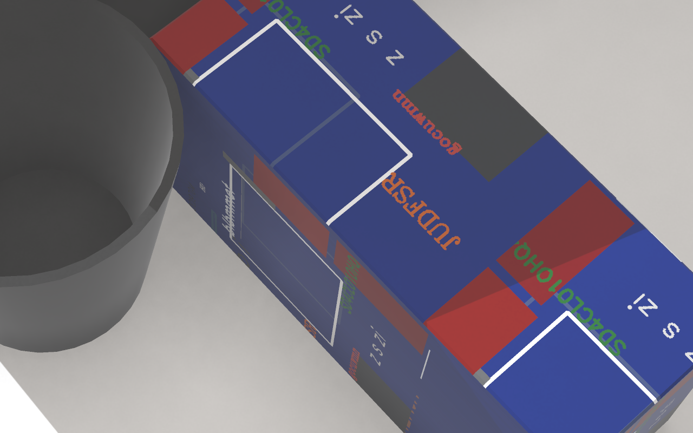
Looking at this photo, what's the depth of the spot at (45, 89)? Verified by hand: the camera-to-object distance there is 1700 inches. About 21.5 inches, going by the photo. Is 1700 inches a typo?
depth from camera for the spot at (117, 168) 22.3 inches
